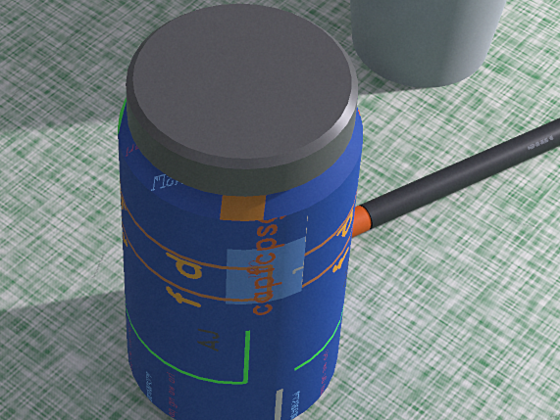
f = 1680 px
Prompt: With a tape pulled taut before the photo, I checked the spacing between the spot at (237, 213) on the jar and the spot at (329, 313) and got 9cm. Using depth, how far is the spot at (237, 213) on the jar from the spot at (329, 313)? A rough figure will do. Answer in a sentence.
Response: The distance from the spot at (237, 213) on the jar to the spot at (329, 313) is 9cm.

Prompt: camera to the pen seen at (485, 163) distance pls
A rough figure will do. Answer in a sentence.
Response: The z-distance from the camera to the pen seen at (485, 163) is 79cm.

